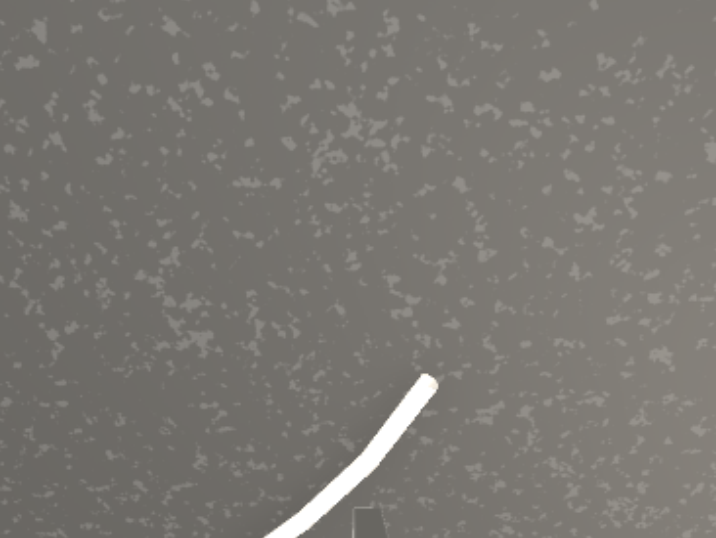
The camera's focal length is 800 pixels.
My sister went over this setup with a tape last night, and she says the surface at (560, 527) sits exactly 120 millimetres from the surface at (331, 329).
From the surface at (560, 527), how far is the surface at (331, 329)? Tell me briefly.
According to the information above, 120 millimetres.
